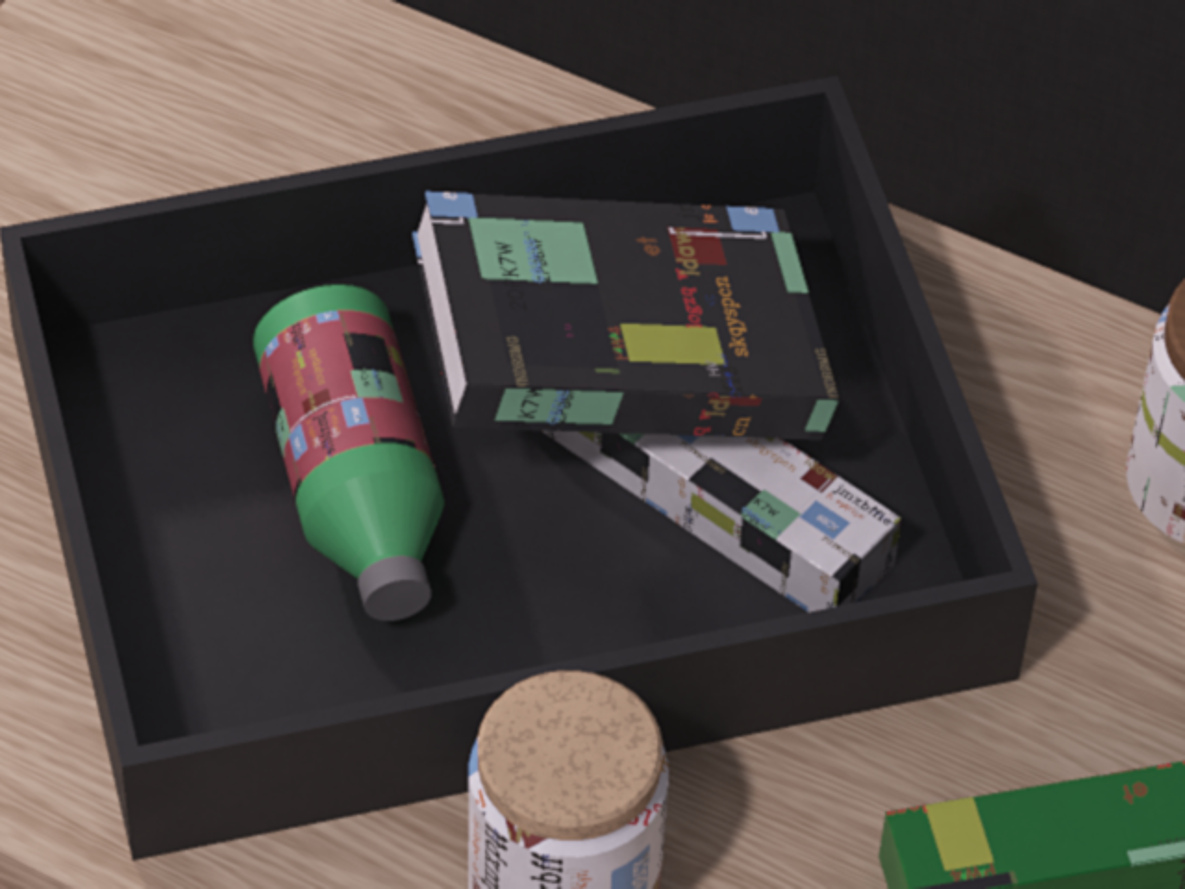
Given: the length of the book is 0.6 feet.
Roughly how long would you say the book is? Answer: 0.6 feet
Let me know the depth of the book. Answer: 6.4 feet
